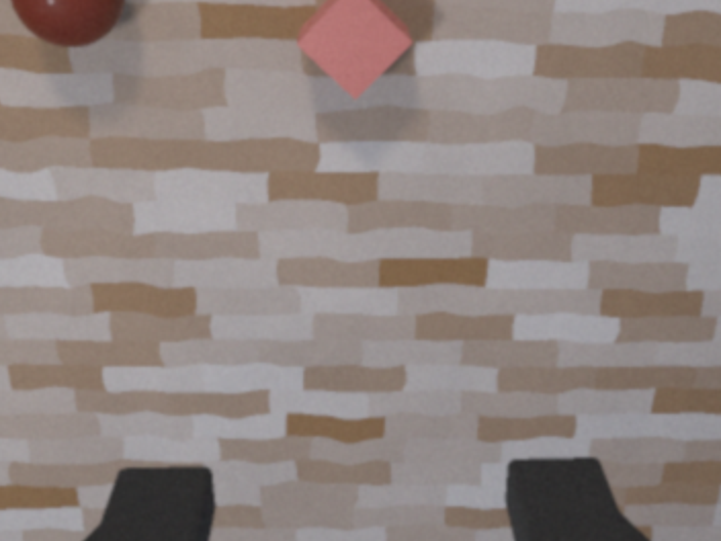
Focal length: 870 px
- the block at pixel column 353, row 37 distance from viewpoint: 0.335 m
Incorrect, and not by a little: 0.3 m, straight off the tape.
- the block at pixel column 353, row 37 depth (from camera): 0.3 m
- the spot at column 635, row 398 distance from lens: 0.404 m
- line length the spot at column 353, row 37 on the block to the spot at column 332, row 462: 0.208 m
